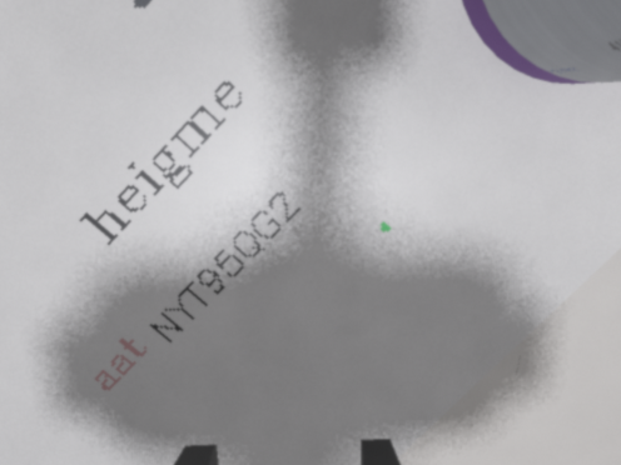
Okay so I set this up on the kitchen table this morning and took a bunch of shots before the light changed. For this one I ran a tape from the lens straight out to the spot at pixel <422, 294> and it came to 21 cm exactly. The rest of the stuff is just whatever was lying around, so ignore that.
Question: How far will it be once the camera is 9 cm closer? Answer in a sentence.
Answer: That comes to 12 cm.

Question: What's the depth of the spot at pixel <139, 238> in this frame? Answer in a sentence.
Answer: That's 20.5 cm.

